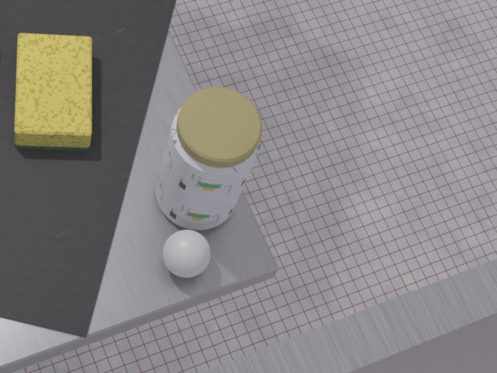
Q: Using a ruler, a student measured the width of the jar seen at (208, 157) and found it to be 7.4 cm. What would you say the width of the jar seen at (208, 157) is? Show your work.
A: Actual span ≈ 7.4 cm (your figure)
Answer: 7.4 cm
